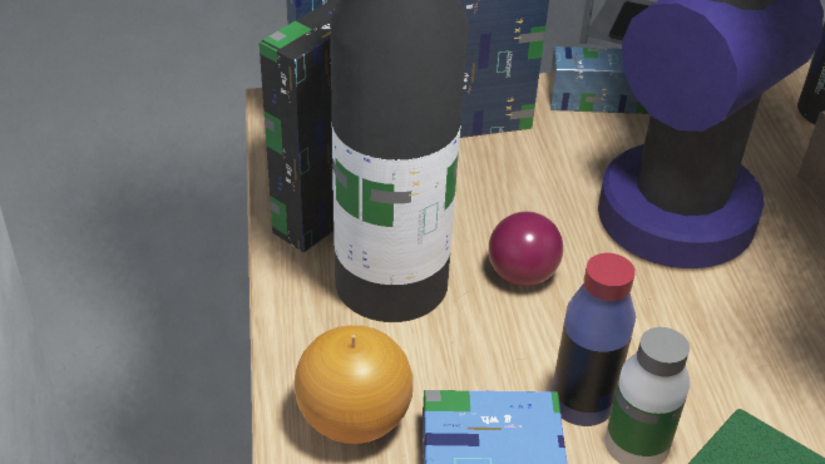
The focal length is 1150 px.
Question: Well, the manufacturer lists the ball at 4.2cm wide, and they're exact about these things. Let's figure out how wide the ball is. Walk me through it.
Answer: True size ≈ 4.2 cm (as stated)
There's nothing to calculate: the width is 4.2 cm.
